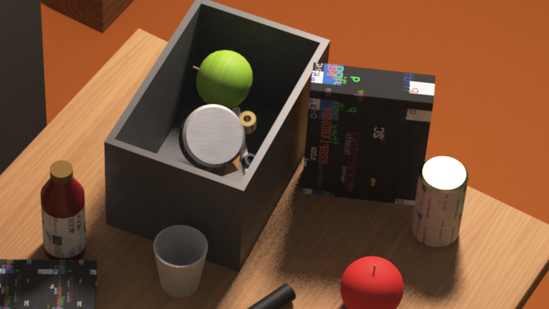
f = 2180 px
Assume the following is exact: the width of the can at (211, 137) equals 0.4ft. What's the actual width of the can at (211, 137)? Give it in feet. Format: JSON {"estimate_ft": 0.4}
